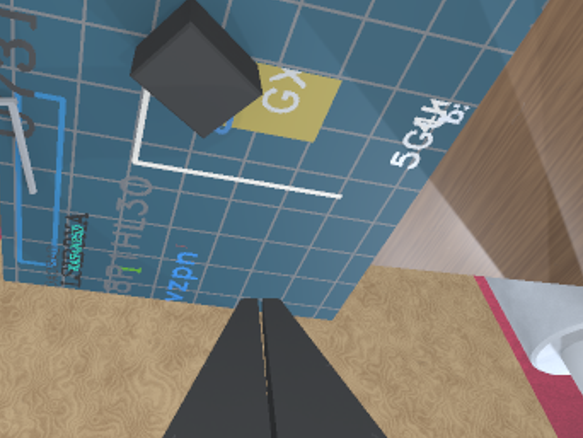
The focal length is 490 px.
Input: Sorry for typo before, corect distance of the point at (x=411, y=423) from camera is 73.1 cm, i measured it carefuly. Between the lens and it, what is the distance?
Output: 73.1 cm.
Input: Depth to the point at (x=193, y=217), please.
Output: 33.8 cm.
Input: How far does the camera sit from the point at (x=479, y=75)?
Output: 28.7 cm.
